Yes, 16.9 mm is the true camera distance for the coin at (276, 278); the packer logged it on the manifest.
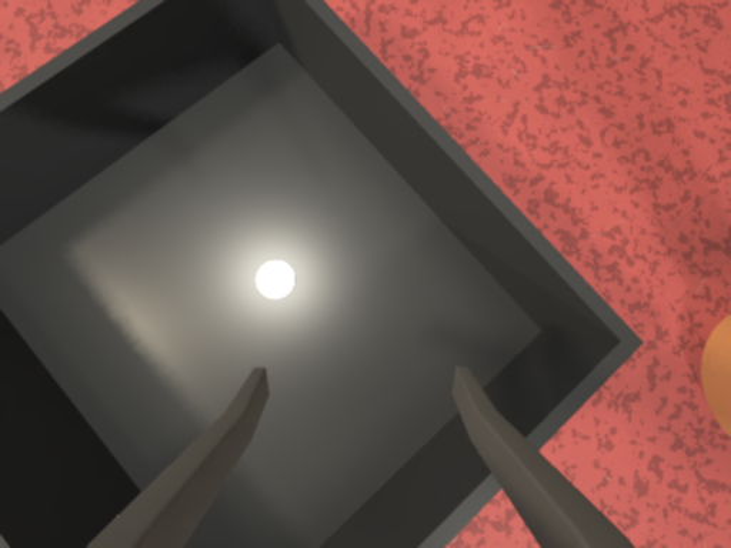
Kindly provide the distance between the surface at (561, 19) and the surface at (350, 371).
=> ~27.3 cm
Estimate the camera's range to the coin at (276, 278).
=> I think there's been a mix-up: it looks like 16.9 cm, not 16.9 mm.
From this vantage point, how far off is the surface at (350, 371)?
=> ~16.7 cm
